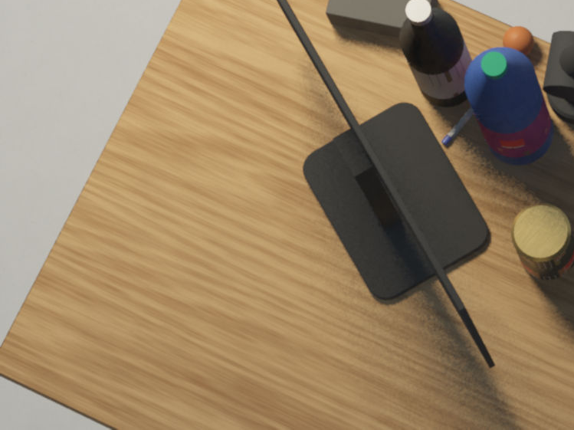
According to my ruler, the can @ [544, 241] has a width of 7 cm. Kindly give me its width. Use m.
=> 0.07 metres
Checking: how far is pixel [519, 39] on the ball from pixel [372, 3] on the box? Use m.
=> I get 0.18 metres.
